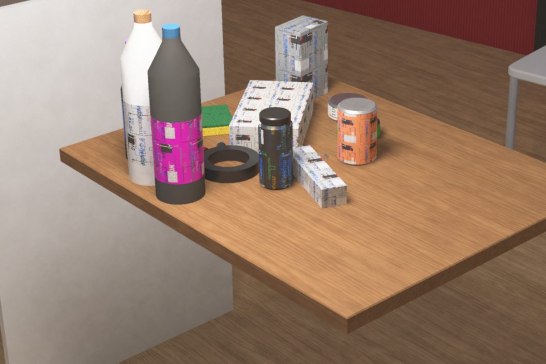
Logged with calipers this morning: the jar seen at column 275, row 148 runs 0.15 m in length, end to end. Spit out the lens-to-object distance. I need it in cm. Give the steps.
Physical size ≈ 15.0 cm (your figure)
Opposite edges: (274, 107), (276, 189)
Apparent size = √((276 − 274)² + (189 − 107)²) = 82 px
Focal length ≈ 1180 px
Distance = focal length × physical size ÷ apparent size = 1180 × 15.0 ÷ 82 = 215.9 cm
